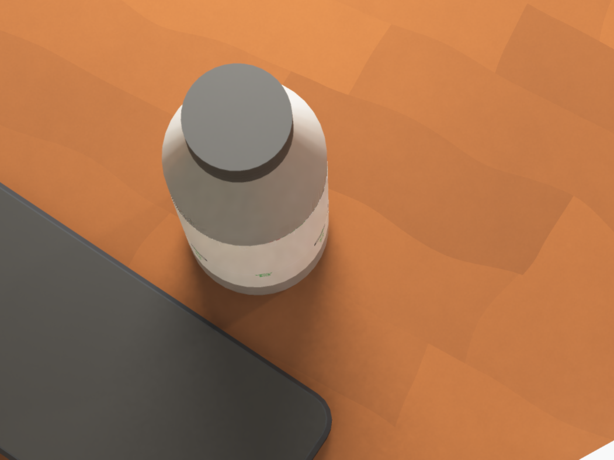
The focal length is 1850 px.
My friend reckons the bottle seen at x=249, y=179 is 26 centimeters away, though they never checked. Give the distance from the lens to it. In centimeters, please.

50.4

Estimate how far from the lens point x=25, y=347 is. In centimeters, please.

61.3

